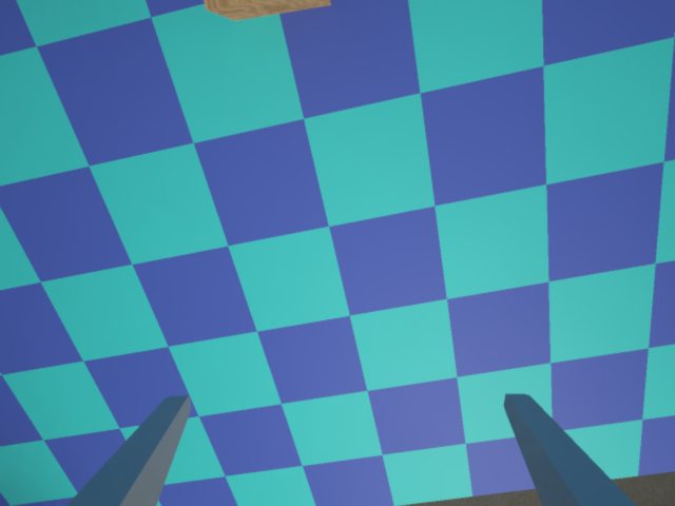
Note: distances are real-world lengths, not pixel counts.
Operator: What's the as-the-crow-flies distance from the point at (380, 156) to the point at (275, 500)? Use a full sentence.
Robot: The direct distance between the point at (380, 156) and the point at (275, 500) works out to 8.8 inches.
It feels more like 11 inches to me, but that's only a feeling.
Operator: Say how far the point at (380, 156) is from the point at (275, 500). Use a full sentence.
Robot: A string stretched from the point at (380, 156) to the point at (275, 500) would measure 8.8 inches.
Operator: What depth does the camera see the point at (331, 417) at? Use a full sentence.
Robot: The distance between the lens and the point at (331, 417) is 9.7 inches.
